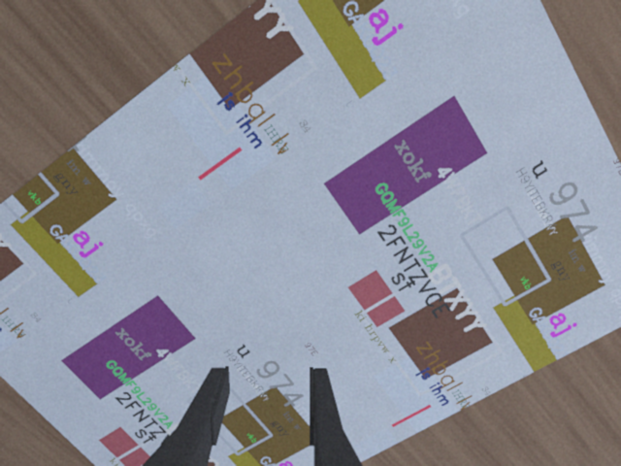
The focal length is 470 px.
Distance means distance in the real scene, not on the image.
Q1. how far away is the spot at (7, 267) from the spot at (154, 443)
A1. The distance is about 5 inches.

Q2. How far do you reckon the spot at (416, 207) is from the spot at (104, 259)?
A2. 6 inches

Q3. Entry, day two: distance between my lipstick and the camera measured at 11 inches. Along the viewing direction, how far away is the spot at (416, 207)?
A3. That's 8 inches.

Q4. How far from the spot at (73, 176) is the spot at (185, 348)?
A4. ~4 inches

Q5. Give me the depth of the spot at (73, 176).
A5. The camera is 8 inches from the spot at (73, 176).

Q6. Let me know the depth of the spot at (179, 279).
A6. I'd estimate 9 inches.

